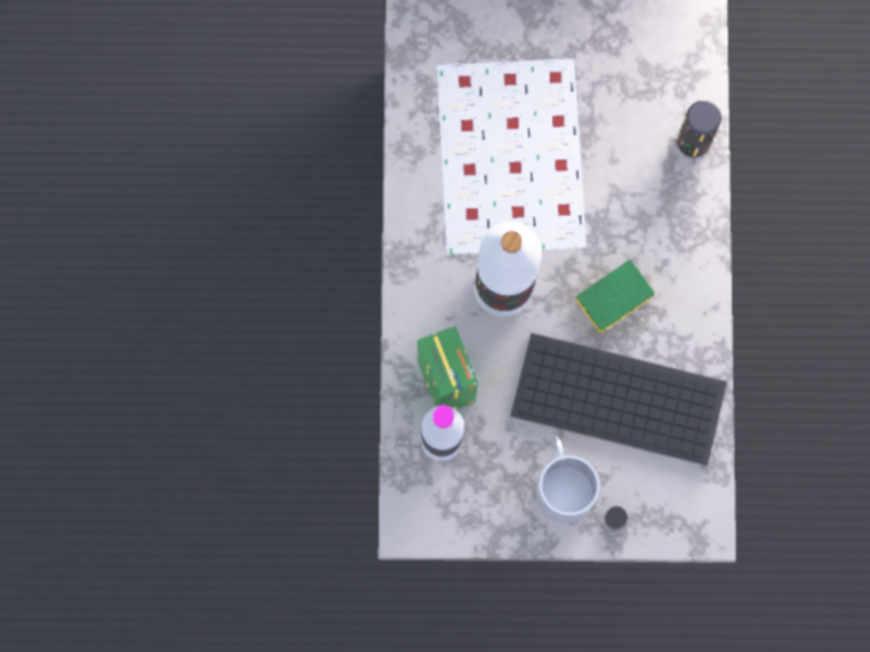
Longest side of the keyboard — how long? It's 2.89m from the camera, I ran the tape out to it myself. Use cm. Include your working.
Depth = 289.0 cm (as stated)
Opposite edges: (521, 374), (717, 423)
Size in the image = √((717 - 521)² + (423 - 374)²) = 202 px
Focal length ≈ 2360 px
Physical size = depth × size in the image / focal length = 289.0 × 202 / 2360 = 24.7 cm
